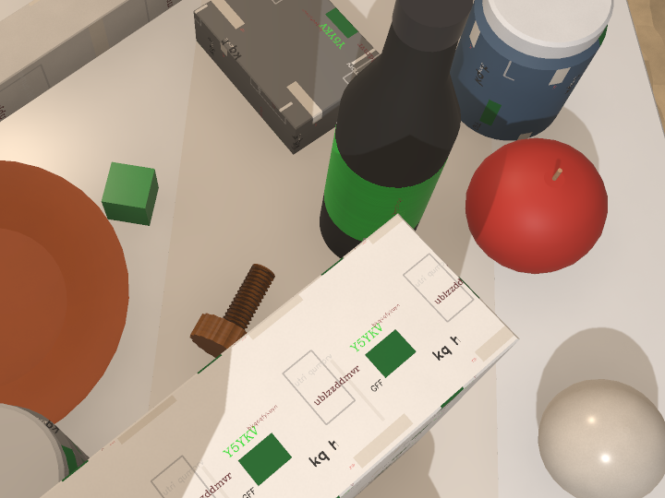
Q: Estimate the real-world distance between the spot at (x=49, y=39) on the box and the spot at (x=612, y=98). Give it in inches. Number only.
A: 14.8
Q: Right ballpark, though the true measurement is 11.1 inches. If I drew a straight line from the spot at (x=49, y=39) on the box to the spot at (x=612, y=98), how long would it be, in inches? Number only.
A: 11.1
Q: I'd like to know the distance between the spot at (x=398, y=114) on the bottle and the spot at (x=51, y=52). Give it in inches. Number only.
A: 7.9
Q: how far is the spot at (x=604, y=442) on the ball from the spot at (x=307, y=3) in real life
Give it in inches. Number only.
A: 9.6
